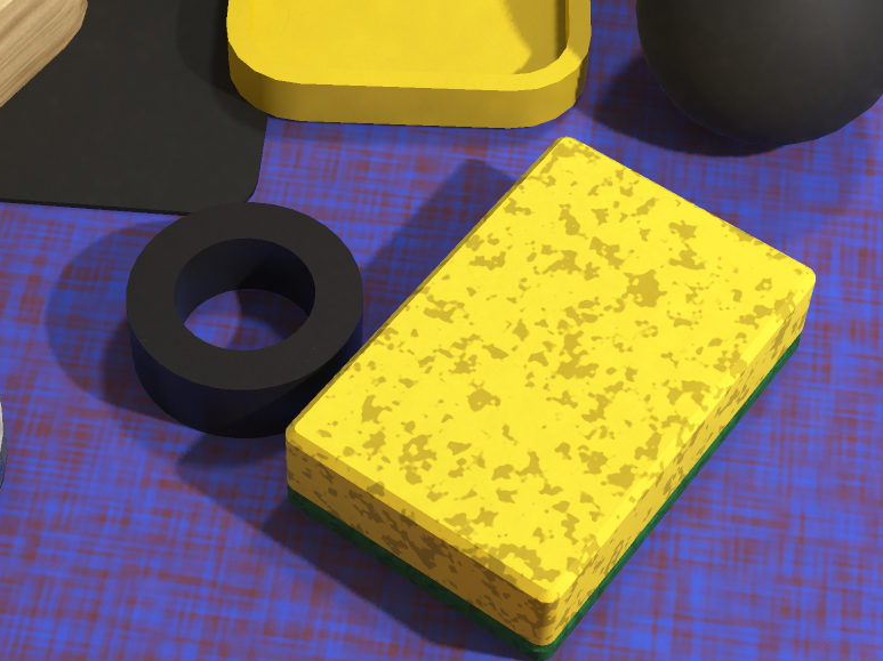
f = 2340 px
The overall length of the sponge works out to 110 millimeters.
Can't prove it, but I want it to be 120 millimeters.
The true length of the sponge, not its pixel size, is 110 millimeters.
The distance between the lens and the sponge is 504 millimeters.
